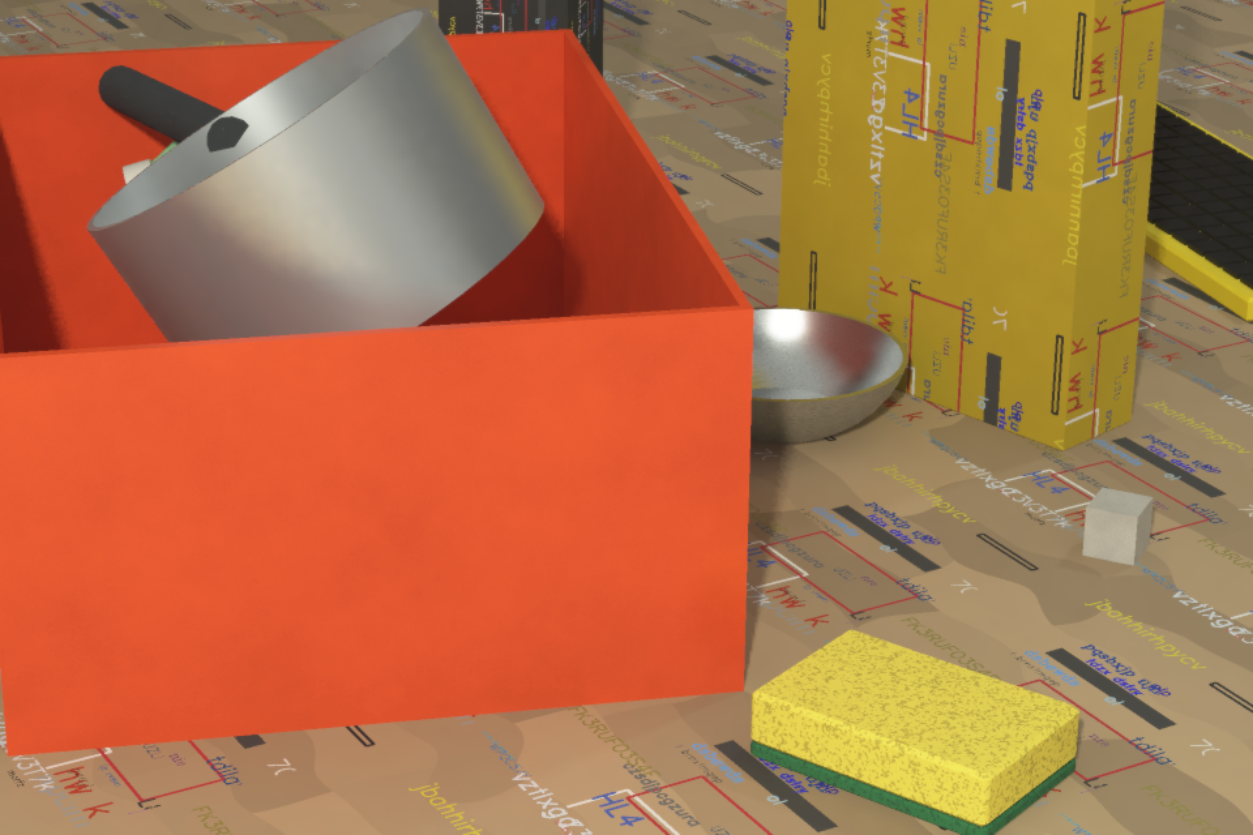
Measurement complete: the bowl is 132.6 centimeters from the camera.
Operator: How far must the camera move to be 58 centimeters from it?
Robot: That comes to 74.6 centimeters.
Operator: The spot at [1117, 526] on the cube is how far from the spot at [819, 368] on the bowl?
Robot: 19.8 centimeters
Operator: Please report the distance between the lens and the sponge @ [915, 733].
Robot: The depth is 100.1 centimeters.
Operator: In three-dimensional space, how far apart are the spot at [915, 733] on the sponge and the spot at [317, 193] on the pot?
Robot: I get 26.8 centimeters.
